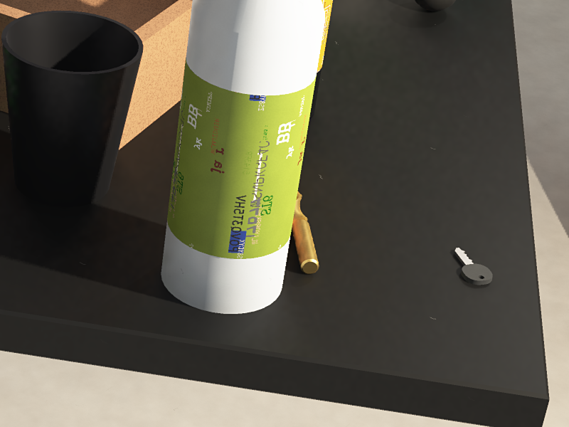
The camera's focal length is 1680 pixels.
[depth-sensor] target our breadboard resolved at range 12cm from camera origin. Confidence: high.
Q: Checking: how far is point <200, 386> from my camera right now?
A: 231.6cm
